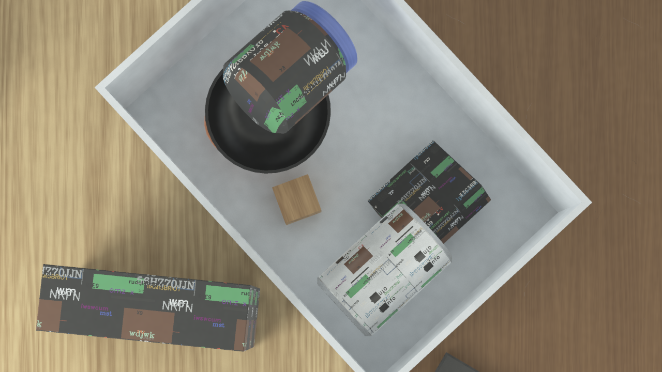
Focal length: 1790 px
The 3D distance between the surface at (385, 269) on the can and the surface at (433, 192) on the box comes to 0.13m.
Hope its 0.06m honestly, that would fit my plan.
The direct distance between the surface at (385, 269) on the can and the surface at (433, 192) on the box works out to 0.13m.
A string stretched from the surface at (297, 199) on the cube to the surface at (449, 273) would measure 0.17m.
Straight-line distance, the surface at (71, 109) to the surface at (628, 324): 0.59m.
